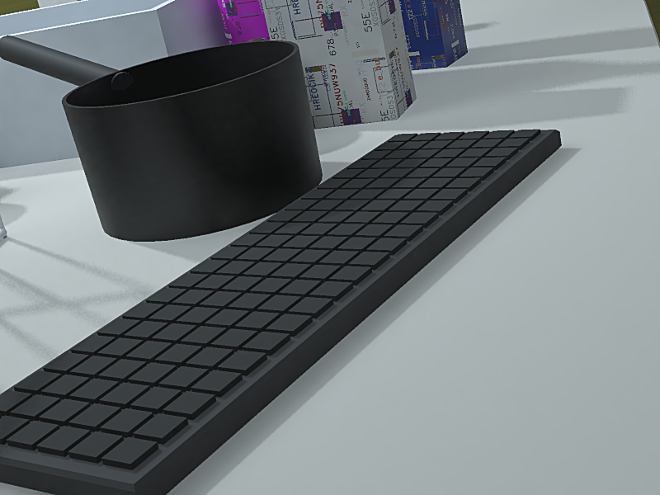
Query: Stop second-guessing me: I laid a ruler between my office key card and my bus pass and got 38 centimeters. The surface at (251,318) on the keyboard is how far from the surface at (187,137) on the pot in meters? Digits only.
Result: 0.204
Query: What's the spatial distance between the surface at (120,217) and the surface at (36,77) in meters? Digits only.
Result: 0.313
